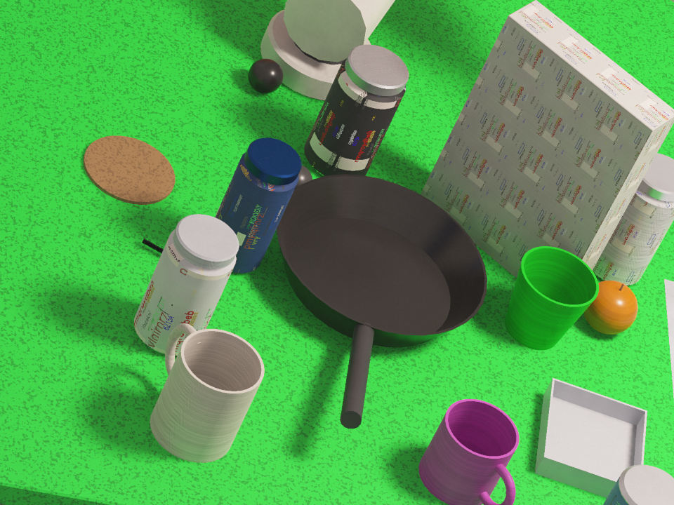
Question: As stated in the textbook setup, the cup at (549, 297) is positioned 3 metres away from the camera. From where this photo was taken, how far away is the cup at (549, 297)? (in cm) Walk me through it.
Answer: Distance from the camera = 300.0 cm (from the question)
No estimate is needed, so the answer is 300.0 cm.
